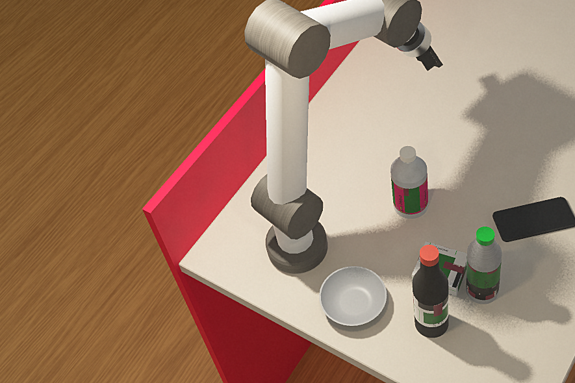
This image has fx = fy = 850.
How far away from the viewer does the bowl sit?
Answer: 1.57 m
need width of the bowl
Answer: 0.12 m
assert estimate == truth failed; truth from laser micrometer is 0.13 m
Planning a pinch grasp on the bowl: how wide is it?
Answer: 0.13 m
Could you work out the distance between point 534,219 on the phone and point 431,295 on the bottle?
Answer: 0.36 m
